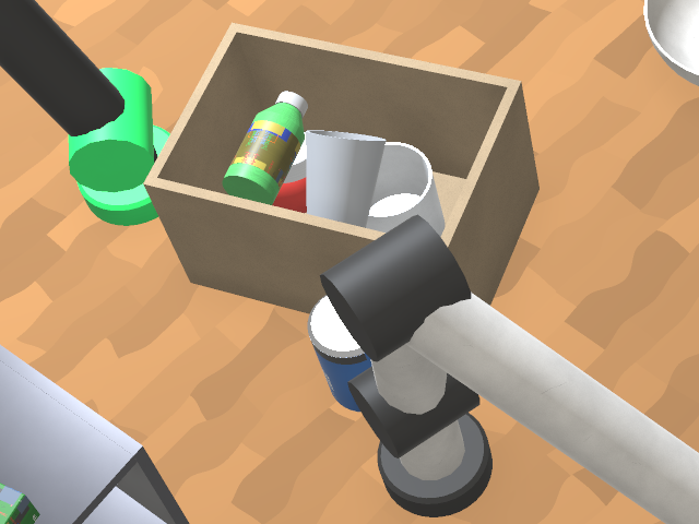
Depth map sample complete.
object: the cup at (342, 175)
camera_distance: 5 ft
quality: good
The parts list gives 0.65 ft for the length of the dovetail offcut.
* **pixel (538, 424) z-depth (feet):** 4
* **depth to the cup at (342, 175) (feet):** 5
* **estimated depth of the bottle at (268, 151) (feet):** 5
